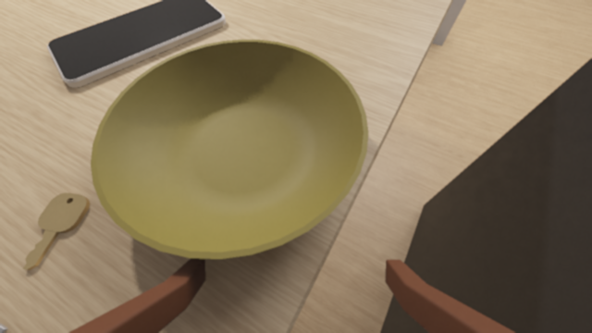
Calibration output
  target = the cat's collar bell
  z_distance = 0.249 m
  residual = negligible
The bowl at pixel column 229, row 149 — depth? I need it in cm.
about 18.1 cm
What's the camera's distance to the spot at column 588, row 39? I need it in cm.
about 159.9 cm
